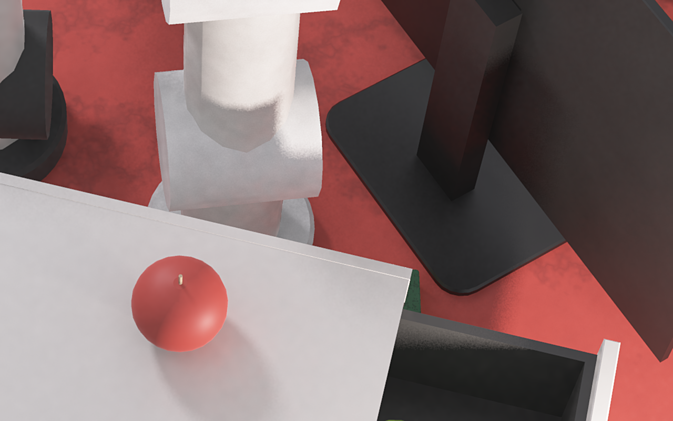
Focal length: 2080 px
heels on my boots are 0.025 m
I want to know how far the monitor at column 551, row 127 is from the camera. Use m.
1.65 m.

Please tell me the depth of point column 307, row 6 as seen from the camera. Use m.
1.45 m.

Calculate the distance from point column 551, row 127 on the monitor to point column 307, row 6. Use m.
0.29 m.

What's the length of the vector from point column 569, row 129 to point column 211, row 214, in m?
0.3 m.

